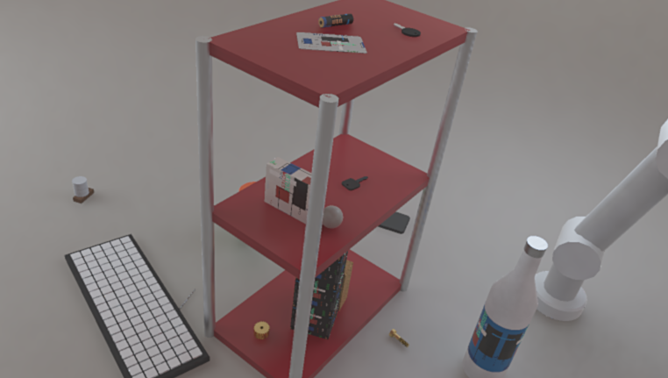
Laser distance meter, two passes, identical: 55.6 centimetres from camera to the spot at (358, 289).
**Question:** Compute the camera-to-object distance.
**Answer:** 55.6 centimetres

